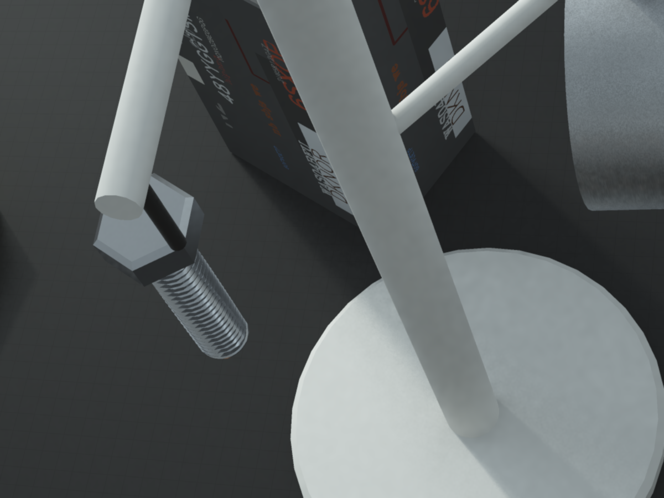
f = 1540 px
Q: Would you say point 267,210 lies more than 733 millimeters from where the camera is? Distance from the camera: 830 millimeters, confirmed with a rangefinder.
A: Yes
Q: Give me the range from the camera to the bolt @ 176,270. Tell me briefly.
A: It's 358 millimeters away.
